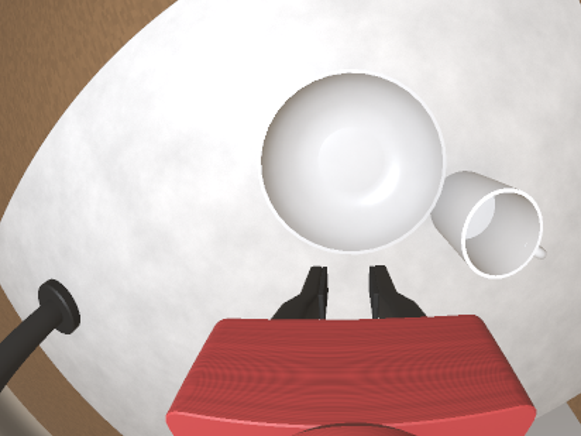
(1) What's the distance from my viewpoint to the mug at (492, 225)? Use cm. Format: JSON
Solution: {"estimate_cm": 24.9}
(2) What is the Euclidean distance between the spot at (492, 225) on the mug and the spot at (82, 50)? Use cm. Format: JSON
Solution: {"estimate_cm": 160.5}
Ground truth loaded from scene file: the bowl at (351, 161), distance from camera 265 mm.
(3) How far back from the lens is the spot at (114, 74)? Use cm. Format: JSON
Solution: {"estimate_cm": 28}
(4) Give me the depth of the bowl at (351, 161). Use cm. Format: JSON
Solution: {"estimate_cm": 26.5}
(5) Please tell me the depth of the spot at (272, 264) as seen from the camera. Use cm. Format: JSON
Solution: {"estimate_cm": 31}
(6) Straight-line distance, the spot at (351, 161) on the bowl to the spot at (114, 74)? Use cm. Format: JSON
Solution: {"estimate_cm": 27.7}
